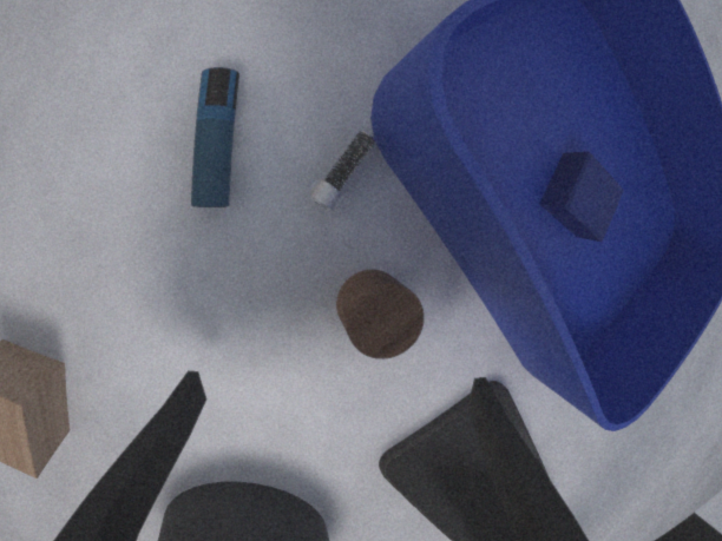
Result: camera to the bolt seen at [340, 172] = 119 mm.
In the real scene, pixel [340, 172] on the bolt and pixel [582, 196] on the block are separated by 94 mm, point to point.
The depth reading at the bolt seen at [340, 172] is 119 mm.
